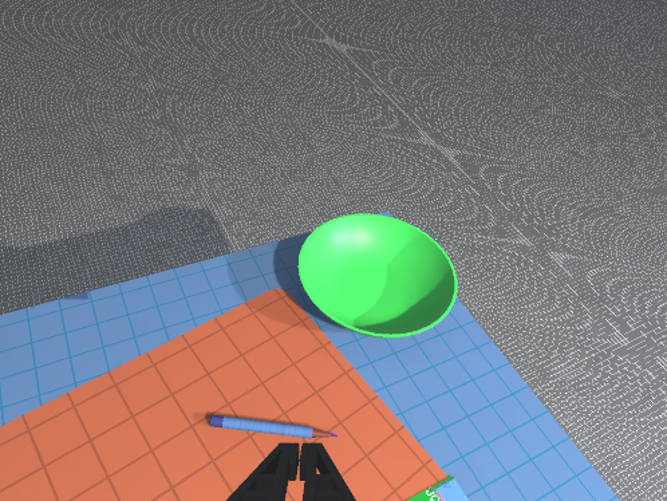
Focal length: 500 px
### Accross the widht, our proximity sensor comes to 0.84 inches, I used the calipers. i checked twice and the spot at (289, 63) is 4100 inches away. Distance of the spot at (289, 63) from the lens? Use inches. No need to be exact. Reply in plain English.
I think there's been a mix-up: it looks like 96 inches, not 4100 inches.

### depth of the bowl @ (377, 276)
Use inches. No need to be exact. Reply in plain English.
The bowl @ (377, 276) sits about 23 inches away.

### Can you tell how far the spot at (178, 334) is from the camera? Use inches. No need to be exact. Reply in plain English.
20 inches, roughly.

